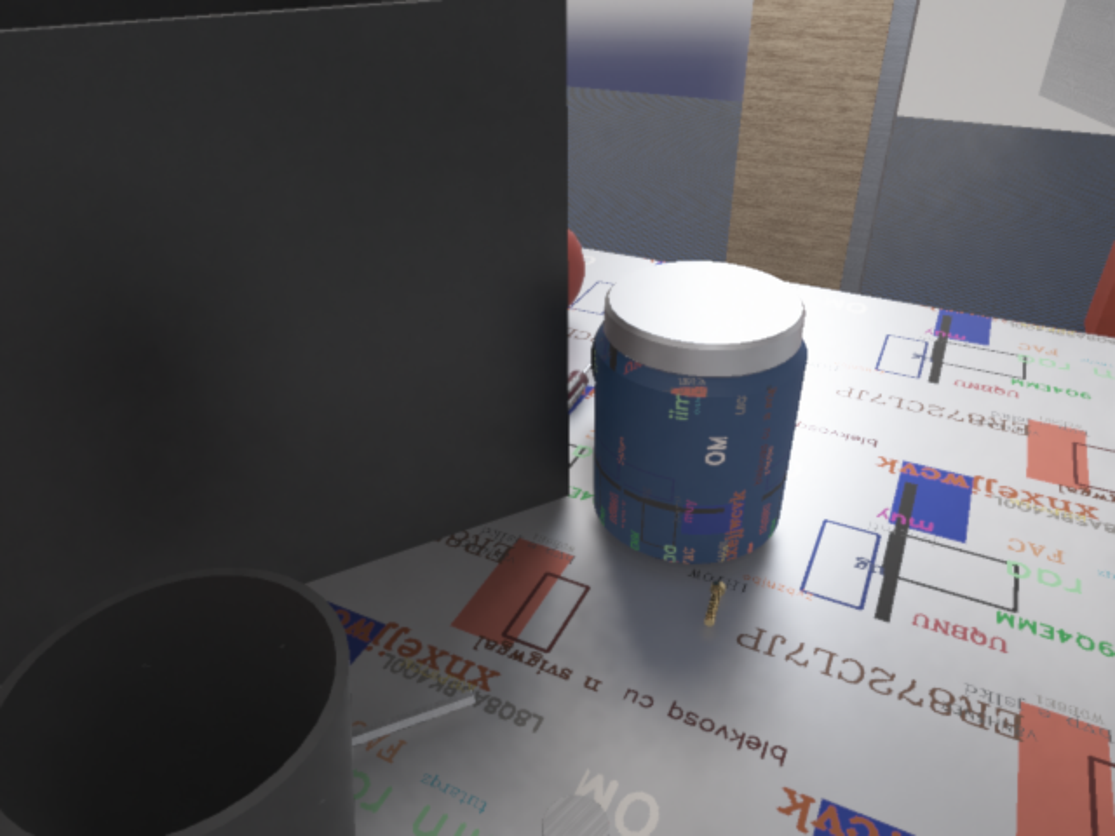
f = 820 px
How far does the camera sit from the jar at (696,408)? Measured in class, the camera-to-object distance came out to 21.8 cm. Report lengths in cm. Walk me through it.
Distance from the camera ≈ 21.8 cm (as stated)
No estimate is needed, so the answer is 21.8 cm.
